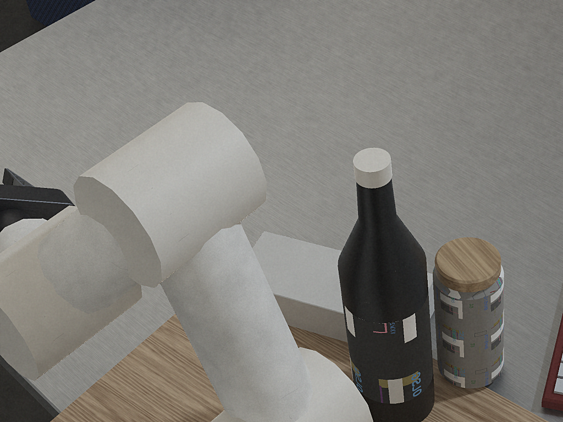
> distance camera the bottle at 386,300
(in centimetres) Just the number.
99
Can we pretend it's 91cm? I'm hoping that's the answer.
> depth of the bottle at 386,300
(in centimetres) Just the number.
99
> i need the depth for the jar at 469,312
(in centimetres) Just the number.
105
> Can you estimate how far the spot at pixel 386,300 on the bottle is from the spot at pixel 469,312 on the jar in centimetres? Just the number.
10
